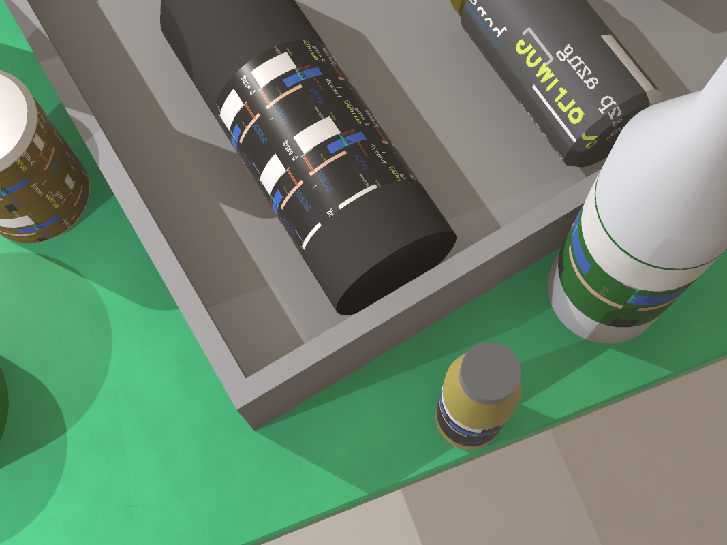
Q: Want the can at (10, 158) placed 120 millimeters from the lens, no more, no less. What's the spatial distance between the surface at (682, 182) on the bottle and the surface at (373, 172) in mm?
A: 198
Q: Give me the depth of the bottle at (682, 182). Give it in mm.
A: 405
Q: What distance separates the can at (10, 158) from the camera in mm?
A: 535
